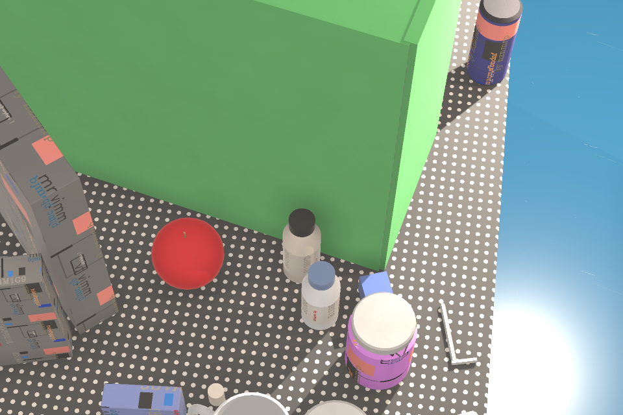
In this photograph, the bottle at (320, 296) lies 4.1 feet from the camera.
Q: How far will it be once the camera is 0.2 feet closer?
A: 3.9 feet
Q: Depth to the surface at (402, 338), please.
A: 3.9 feet
